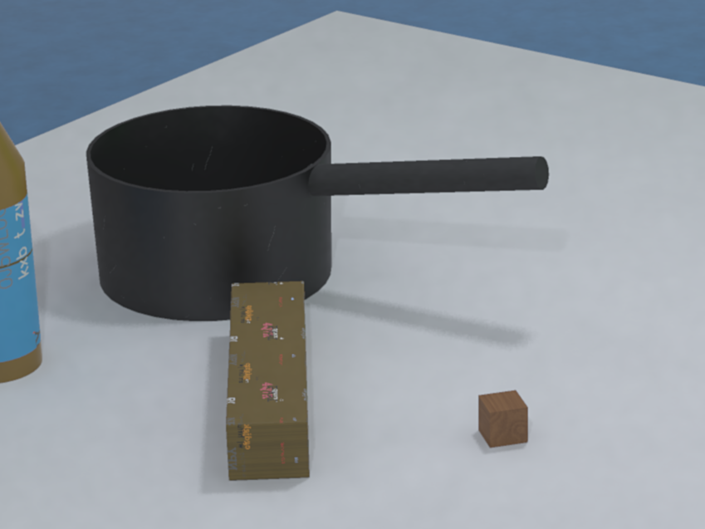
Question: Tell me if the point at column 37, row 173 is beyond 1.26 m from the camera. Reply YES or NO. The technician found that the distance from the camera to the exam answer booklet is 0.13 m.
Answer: YES

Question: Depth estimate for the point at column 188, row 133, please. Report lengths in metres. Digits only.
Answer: 1.65

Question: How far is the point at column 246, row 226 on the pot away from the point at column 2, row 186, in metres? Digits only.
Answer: 0.18

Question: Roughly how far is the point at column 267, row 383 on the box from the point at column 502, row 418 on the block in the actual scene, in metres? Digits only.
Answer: 0.14

